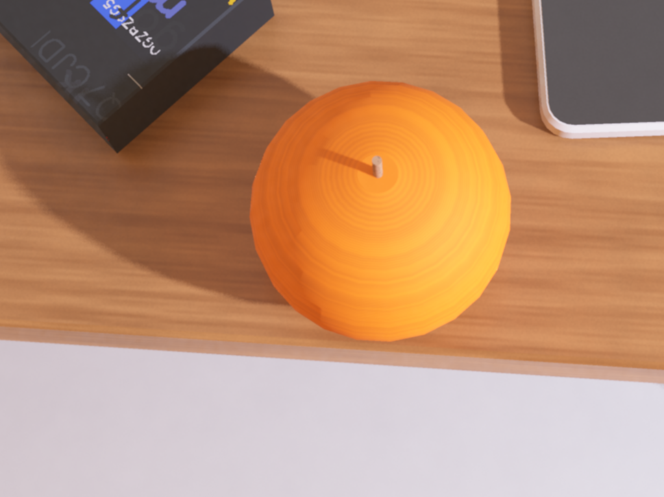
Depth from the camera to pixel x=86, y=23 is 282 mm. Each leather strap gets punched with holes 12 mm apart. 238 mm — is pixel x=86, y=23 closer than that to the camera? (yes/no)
No
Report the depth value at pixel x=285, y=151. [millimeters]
244
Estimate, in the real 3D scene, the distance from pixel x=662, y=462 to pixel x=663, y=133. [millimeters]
553
